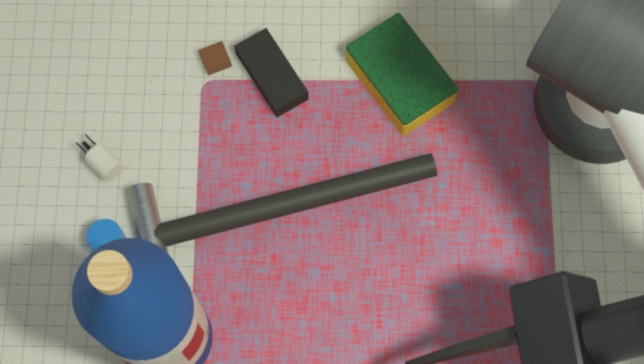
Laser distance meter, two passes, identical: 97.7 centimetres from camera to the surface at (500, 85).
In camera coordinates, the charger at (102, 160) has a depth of 93.3 centimetres.
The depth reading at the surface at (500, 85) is 97.7 centimetres.
